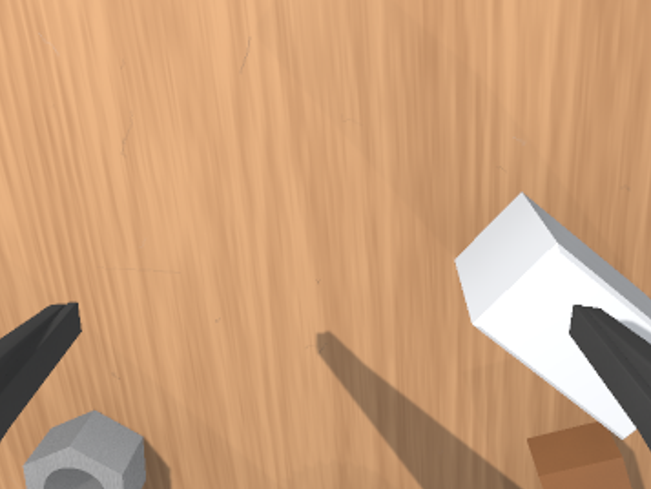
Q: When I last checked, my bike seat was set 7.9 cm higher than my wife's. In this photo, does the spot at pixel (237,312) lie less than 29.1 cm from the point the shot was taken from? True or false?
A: true
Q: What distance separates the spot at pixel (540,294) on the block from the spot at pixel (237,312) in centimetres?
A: 11.1 cm
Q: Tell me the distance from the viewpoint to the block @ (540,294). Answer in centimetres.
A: 15.8 cm
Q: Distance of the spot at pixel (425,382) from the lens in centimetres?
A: 22.5 cm
